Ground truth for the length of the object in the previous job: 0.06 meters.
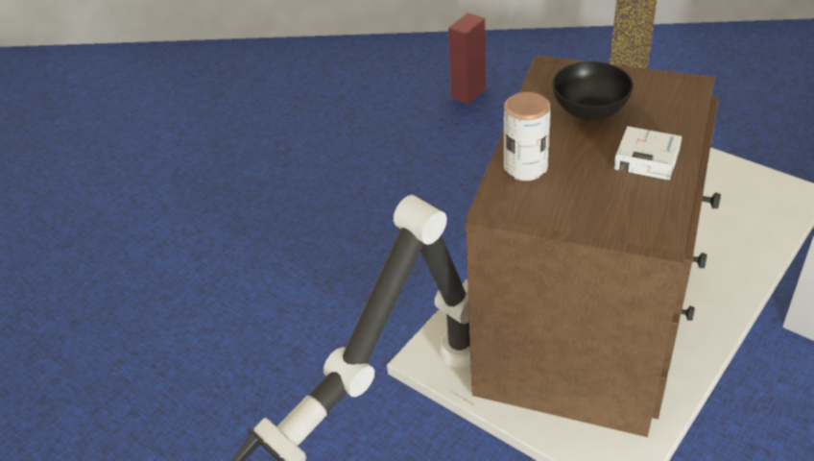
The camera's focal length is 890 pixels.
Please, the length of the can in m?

Along its longest axis, the can measures 0.13 meters.

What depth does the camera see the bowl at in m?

The camera sees the bowl at a depth of 1.49 meters.

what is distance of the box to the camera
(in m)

The z-distance from the camera to the box is 1.33 meters.

